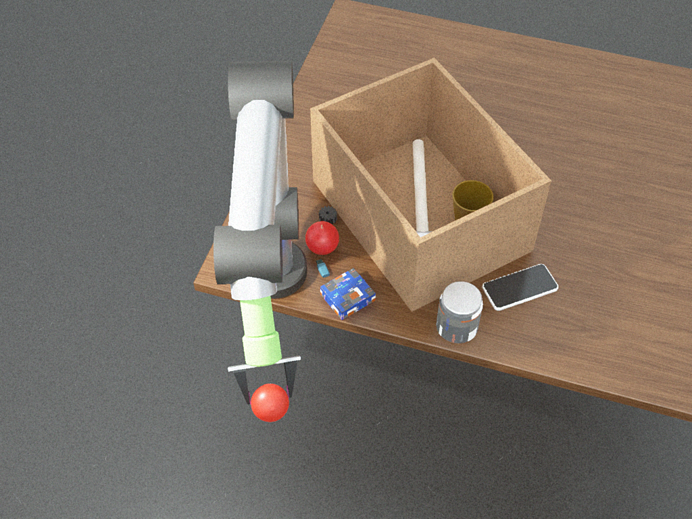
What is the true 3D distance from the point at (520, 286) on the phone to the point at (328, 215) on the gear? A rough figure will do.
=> About 0.4 m, straight-line.
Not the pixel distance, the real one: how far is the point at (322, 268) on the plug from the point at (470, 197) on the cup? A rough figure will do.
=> The distance is about 0.4 m.
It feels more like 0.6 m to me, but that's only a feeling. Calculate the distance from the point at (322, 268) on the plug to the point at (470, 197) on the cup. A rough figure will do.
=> roughly 0.4 m
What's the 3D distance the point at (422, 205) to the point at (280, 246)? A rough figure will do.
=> Just about 0.5 m.
